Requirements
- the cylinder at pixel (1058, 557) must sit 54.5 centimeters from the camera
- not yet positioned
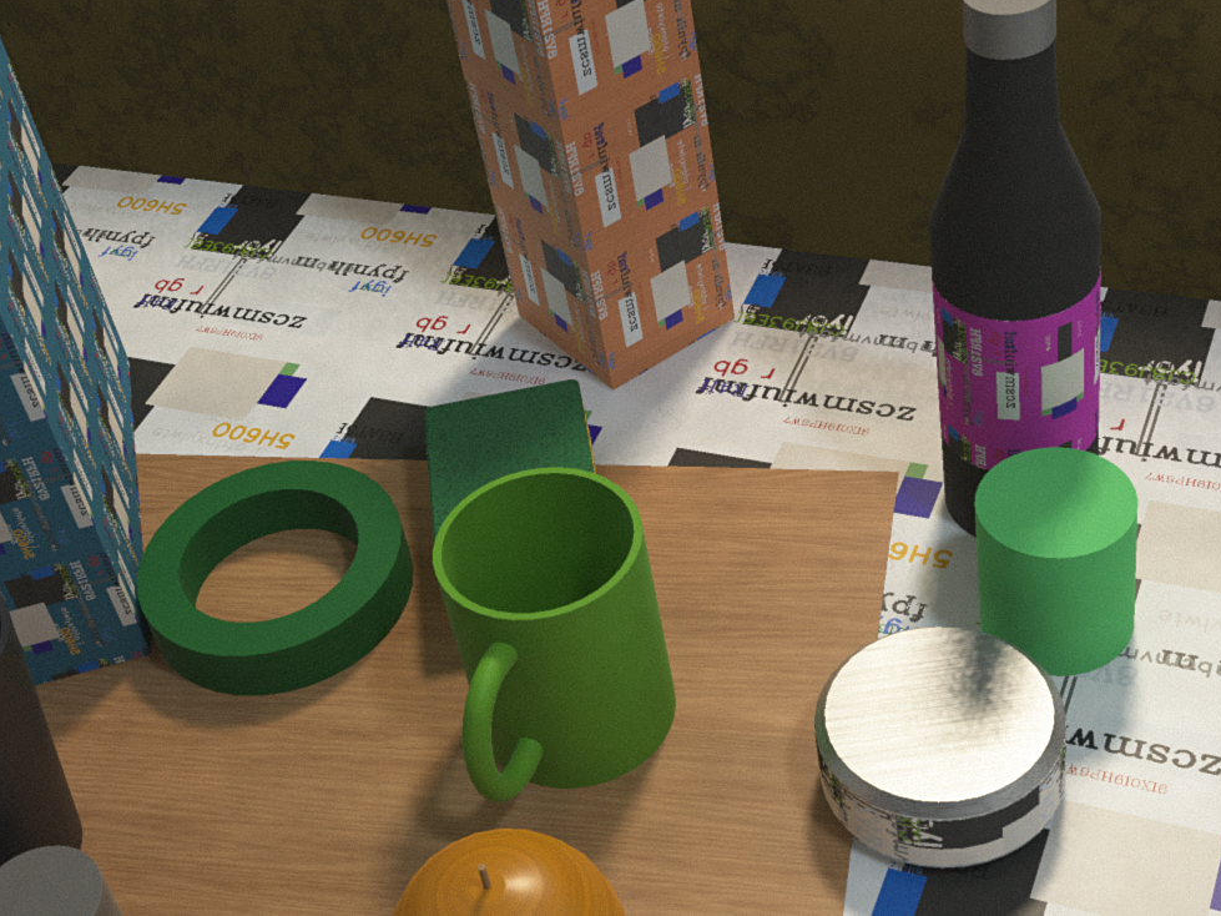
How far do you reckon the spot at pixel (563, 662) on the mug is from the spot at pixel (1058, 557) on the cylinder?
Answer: It's about 17.6 centimeters.
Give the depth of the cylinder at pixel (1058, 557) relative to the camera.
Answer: Roughly 70.6 centimeters from the viewpoint.
